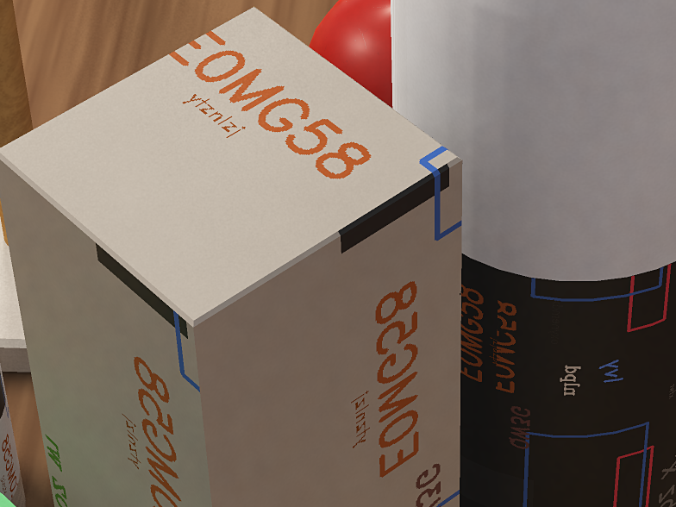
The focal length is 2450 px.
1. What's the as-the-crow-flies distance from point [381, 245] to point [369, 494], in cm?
approx 7.8 centimetres
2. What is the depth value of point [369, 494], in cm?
I'd say 56.8 centimetres.
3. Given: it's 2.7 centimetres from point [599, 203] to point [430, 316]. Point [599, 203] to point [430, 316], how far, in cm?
2.7 centimetres
